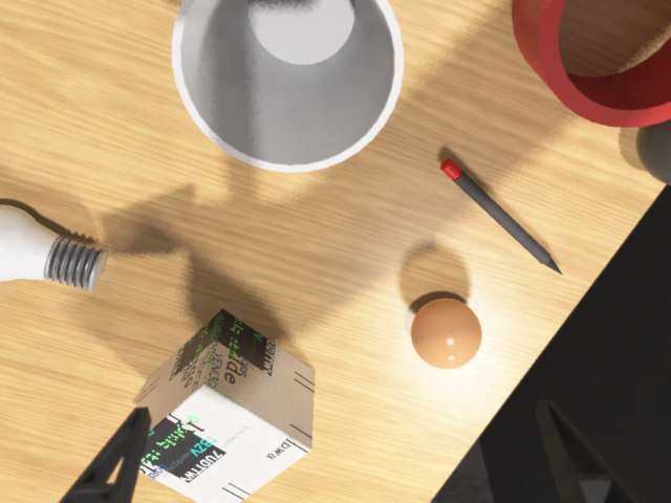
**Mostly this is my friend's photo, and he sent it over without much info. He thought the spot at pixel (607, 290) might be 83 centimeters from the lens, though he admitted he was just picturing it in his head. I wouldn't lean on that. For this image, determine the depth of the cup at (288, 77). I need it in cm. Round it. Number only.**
30

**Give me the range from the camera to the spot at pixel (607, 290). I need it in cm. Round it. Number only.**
84

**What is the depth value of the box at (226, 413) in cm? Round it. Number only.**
35

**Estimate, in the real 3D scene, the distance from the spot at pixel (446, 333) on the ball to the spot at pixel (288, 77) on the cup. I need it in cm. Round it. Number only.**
17

